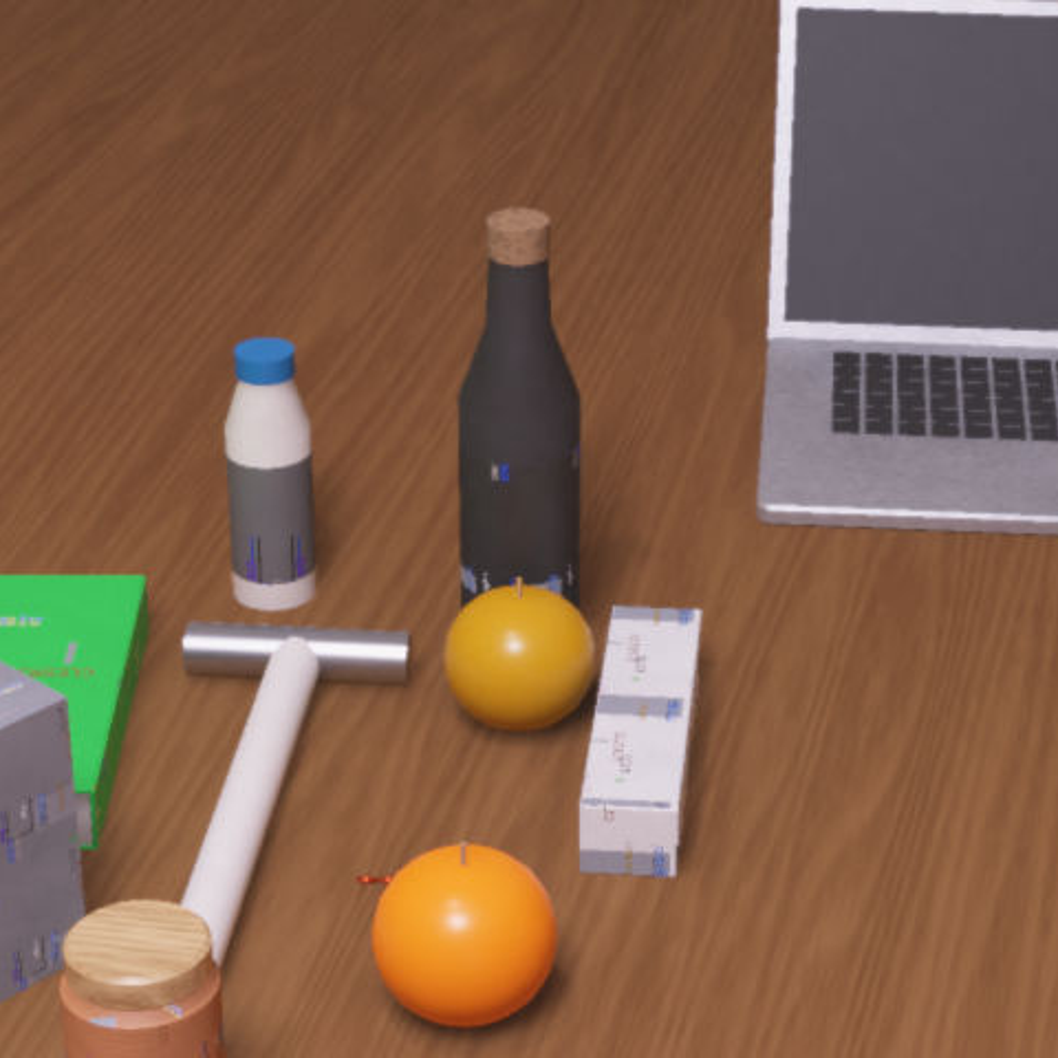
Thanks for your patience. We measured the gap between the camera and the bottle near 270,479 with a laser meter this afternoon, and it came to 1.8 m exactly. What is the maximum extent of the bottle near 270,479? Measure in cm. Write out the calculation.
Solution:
Distance = 180.0 cm (from the question)
Edge pixels: (263, 338), (276, 608)
Size in pixels = √((276 − 263)² + (608 − 338)²) = 270 px
Focal length ≈ 3220 px
True size = distance × size in pixels ÷ focal length = 180.0 × 270 ÷ 3220 = 15.1 cm
